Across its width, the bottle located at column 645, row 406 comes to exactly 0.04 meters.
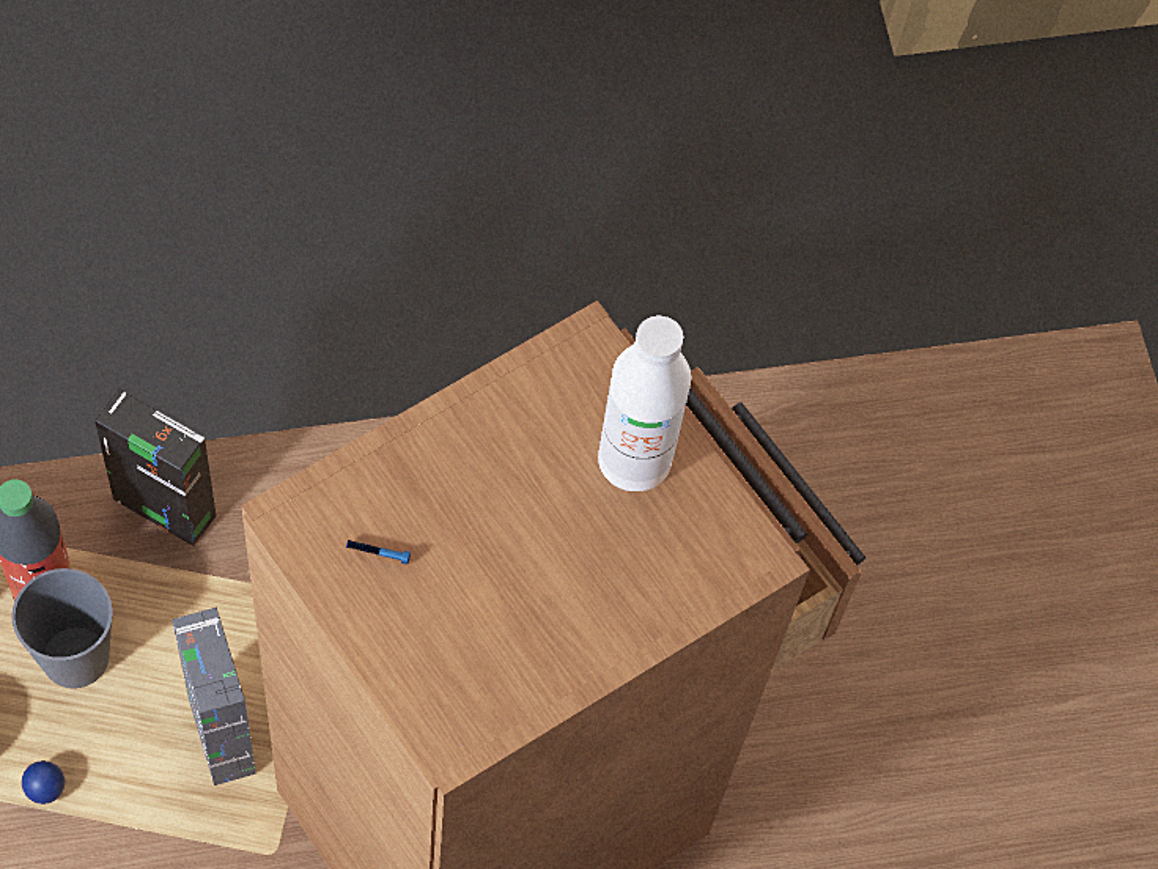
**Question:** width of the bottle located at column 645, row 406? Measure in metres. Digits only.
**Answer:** 0.04

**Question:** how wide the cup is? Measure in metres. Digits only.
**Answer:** 0.07

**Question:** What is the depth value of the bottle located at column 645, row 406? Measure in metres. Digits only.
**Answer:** 1.24

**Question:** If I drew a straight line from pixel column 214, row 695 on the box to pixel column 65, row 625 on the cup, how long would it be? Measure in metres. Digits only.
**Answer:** 0.21

